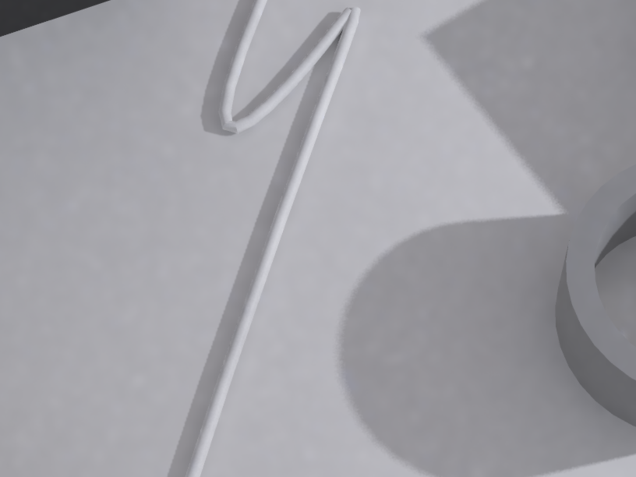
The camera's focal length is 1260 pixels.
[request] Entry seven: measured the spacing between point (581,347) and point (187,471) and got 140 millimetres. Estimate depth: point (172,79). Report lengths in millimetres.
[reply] 503 millimetres.
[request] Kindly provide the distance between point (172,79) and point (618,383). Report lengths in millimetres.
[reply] It comes to 213 millimetres.
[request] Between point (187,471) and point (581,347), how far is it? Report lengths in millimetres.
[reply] You said it's 140 millimetres.
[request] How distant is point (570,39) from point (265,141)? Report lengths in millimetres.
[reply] 126 millimetres
